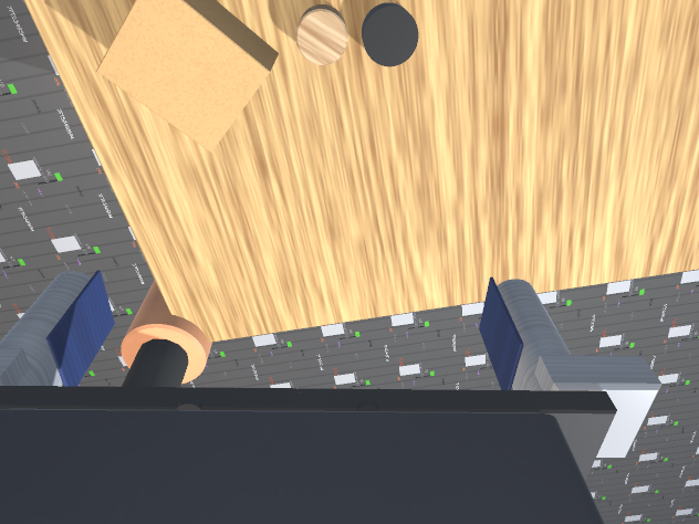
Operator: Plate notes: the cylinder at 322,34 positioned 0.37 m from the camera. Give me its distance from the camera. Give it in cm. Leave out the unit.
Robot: 37
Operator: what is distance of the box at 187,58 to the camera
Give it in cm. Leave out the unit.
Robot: 34.4
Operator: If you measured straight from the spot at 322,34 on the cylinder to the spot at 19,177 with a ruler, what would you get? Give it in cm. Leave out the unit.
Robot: 134.8
